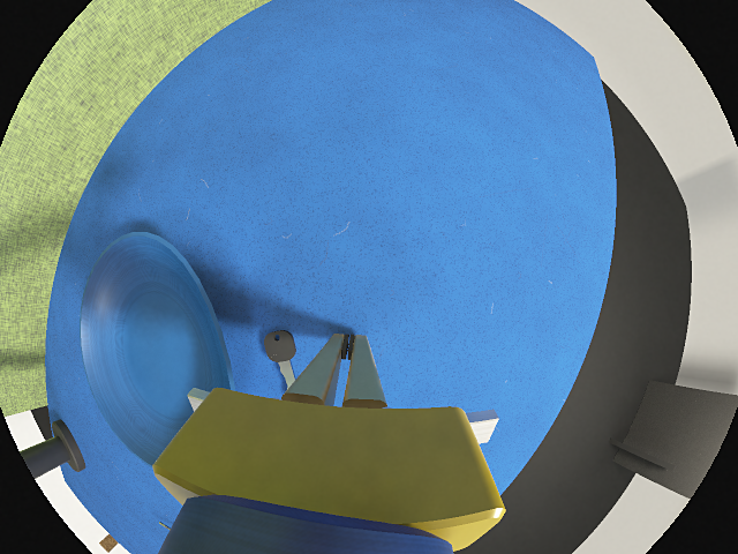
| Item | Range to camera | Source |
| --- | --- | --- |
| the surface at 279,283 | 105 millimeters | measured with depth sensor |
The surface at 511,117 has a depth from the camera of 125 millimeters.
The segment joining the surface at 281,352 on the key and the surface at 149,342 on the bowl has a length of 85 millimeters.
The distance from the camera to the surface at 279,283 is 105 millimeters.
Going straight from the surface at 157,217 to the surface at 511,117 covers 240 millimeters.
